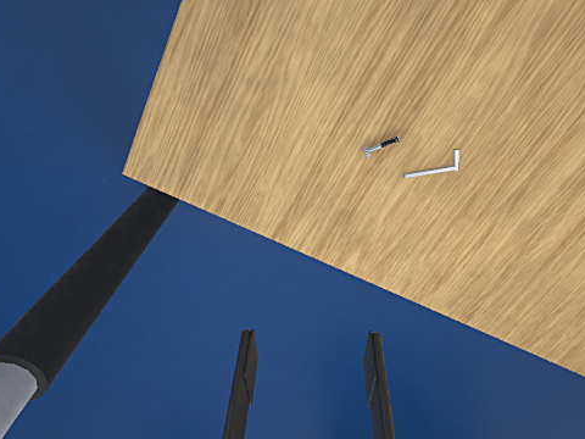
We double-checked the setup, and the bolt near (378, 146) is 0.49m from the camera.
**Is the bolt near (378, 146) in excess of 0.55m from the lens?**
no

